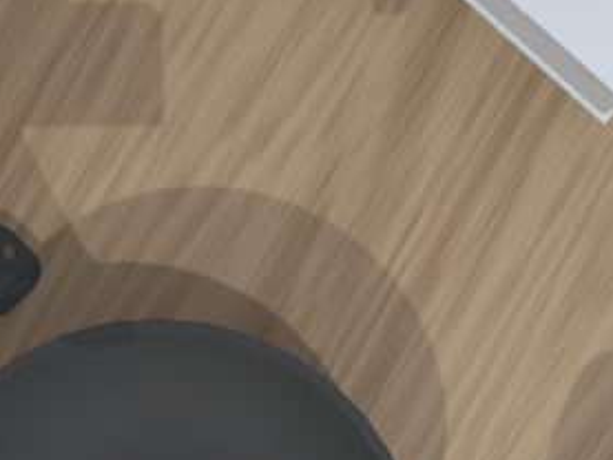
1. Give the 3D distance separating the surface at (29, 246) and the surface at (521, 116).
13.2 cm.
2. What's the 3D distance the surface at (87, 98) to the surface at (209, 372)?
7.7 cm.
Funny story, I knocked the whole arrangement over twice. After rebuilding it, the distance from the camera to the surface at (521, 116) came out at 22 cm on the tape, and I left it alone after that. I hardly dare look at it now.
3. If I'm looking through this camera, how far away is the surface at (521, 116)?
22 cm.
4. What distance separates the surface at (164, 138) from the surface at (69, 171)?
2.5 cm.
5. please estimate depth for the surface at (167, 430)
21.1 cm.
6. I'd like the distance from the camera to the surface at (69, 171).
21.7 cm.
